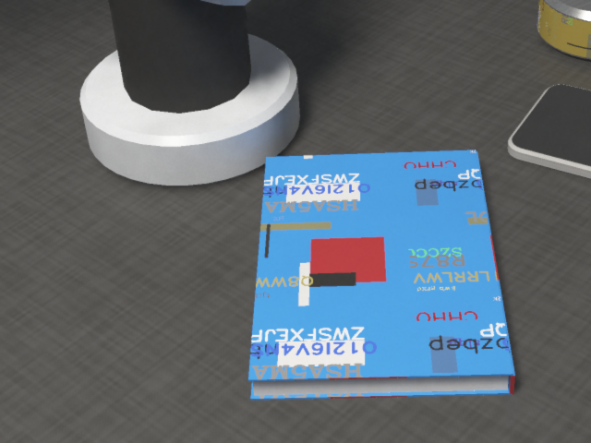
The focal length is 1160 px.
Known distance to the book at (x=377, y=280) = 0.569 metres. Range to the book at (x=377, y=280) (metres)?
The depth is 0.569 metres.
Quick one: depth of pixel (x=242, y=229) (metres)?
0.628 metres.
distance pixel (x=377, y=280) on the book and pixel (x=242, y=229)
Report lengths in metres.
It comes to 0.094 metres.
